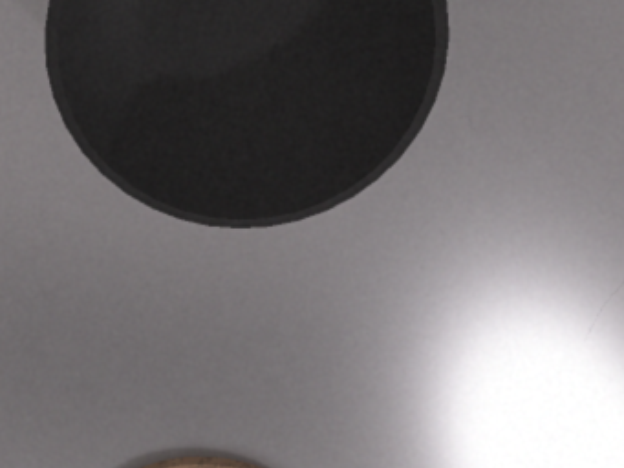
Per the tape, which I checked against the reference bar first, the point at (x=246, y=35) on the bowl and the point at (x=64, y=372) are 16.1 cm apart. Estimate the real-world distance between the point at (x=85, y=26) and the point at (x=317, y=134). 7.6 cm
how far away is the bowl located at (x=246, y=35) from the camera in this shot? 24 cm
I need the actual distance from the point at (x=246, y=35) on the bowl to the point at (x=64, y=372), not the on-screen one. 16.1 cm
